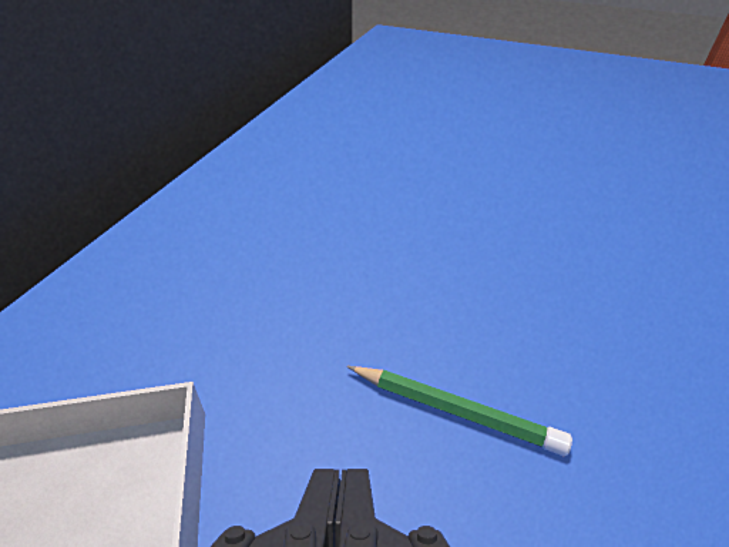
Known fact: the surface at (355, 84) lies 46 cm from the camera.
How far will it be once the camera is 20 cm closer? Going by the figure you gave, it's 26 cm.
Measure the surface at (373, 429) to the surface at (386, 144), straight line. Straight line: 24.4 cm.
